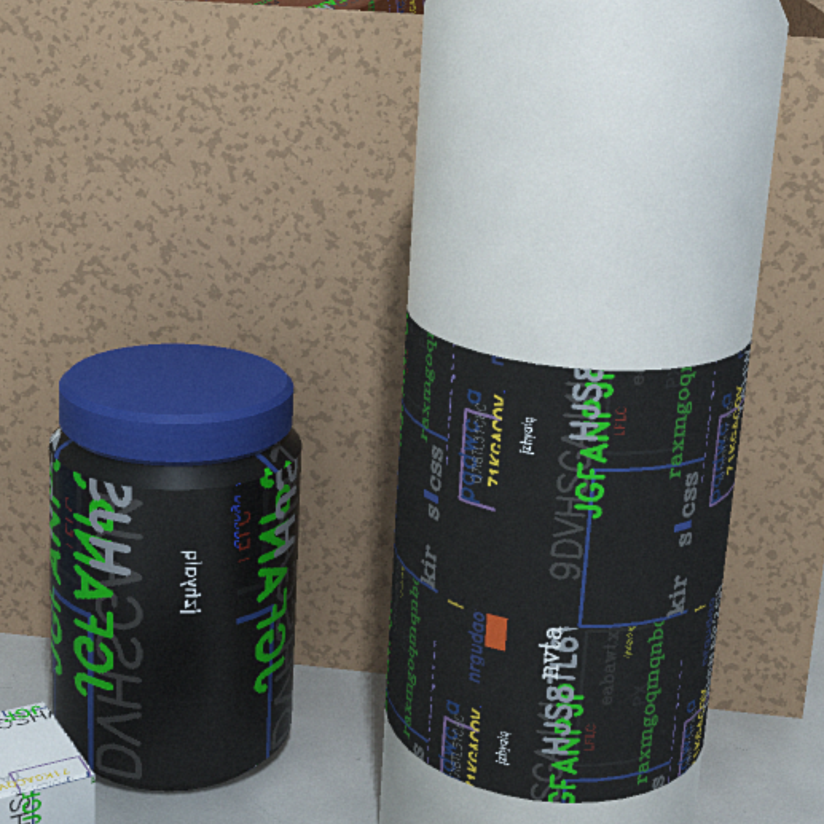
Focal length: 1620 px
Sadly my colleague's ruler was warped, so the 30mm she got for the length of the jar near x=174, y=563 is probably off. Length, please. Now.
131mm
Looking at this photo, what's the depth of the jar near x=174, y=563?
447mm
